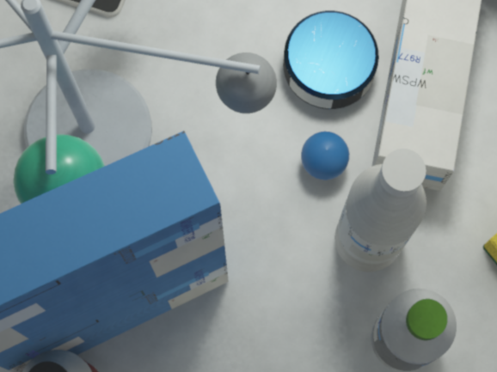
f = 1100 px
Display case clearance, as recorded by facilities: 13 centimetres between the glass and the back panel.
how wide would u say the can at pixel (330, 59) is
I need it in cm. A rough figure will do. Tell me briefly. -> 8 centimetres, roughly.
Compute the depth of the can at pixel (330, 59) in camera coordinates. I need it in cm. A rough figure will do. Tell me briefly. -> Estimated at 97 centimetres.
